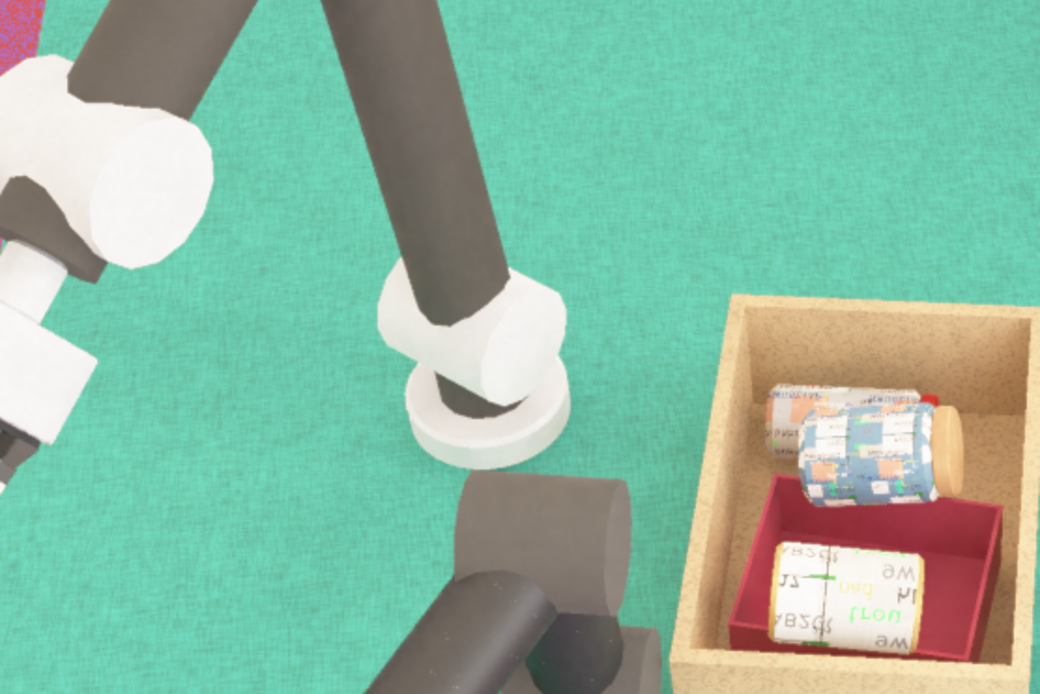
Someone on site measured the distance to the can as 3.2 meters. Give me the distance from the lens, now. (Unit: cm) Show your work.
Depth ≈ 320.0 cm (your figure)
No estimate is needed, so the answer is 320.0 cm.
